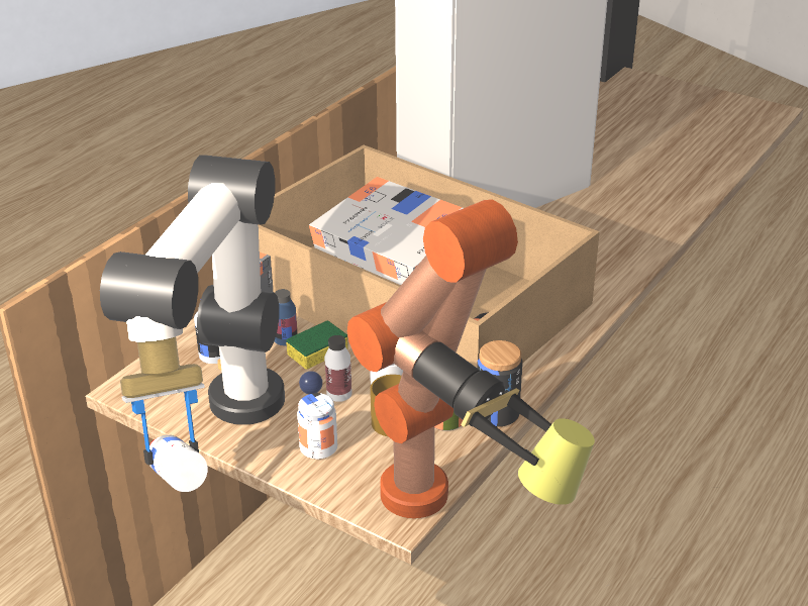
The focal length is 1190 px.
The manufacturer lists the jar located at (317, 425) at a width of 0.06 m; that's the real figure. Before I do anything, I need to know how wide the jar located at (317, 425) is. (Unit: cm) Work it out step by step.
Real size ≈ 6.0 cm (given)
No estimate is needed, so the answer is 6.0 cm.
